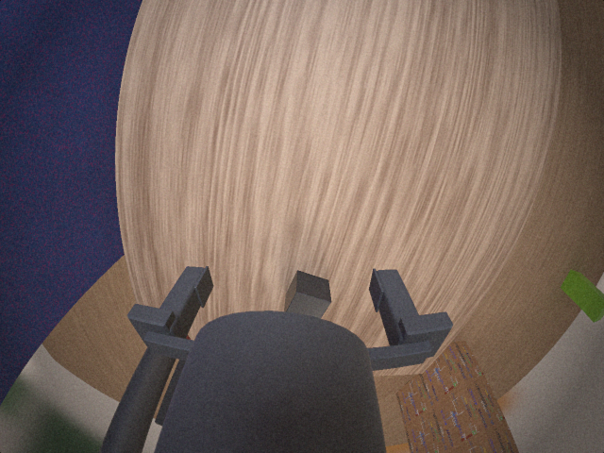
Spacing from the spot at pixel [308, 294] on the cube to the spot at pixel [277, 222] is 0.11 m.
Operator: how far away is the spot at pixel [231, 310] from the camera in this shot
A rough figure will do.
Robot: That's 0.4 m.
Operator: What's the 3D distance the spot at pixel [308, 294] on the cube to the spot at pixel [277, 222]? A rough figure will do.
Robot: Straight line: 0.11 m.
